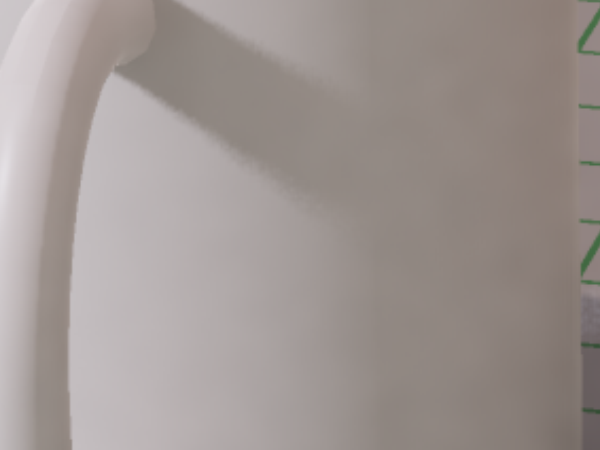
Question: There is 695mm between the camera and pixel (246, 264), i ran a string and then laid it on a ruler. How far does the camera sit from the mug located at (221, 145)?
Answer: 690mm.

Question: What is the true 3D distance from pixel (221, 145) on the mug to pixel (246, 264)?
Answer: 13mm.

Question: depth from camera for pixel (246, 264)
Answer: 695mm.

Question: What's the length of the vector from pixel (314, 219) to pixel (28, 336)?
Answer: 44mm.

